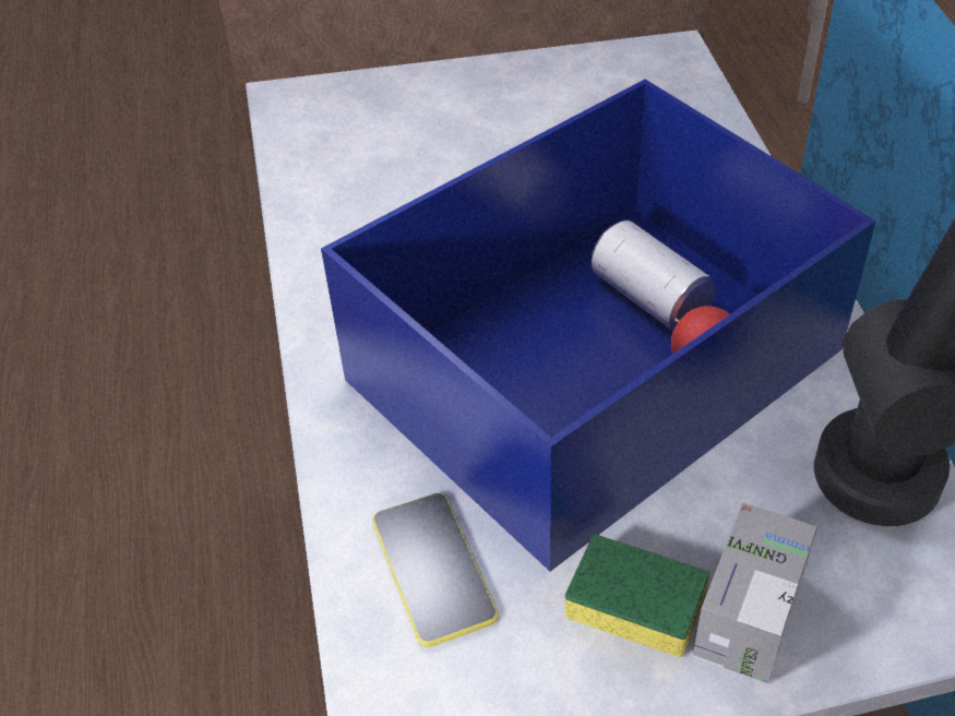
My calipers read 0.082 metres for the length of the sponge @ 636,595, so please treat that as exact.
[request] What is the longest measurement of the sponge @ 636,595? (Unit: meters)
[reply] 0.082 metres.
